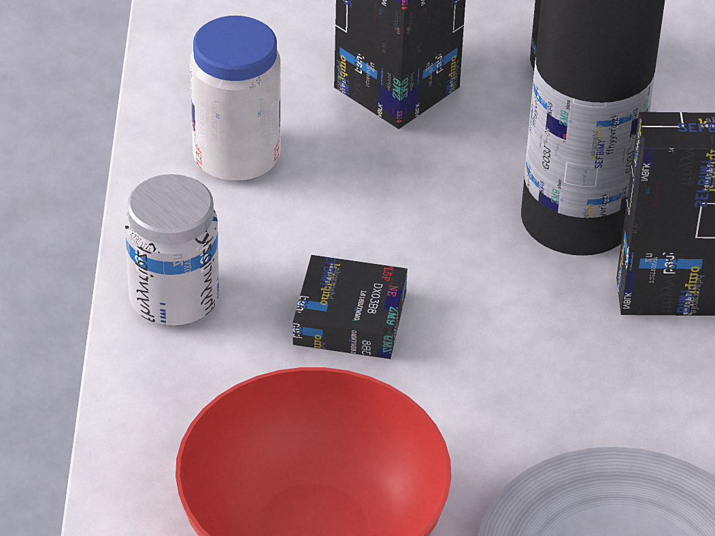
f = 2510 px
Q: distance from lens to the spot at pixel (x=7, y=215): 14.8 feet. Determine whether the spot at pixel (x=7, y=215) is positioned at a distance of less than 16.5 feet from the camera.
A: yes
